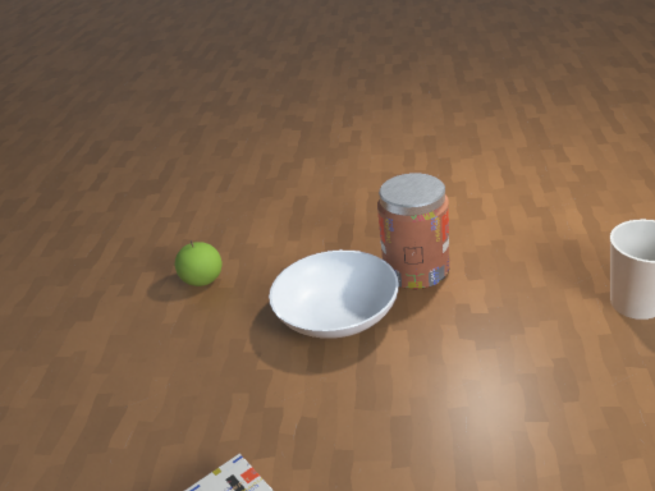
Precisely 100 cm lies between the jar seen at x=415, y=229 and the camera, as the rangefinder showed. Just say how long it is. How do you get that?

Distance from the camera = 100.0 cm (as stated)
Opposite edges: (413, 174), (413, 288)
Span in pixels = 288 − 174 = 114 px
Focal length ≈ 640 px
Real span = distance from the camera × span in pixels / focal length = 100.0 × 114 / 640 = 17.8 cm
